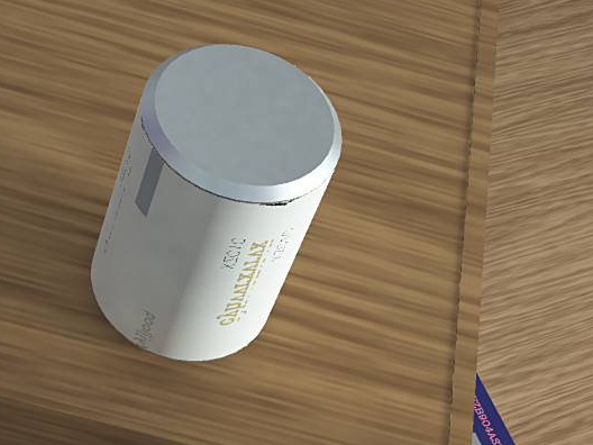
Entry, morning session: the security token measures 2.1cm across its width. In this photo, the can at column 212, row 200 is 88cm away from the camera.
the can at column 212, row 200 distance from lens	88cm.
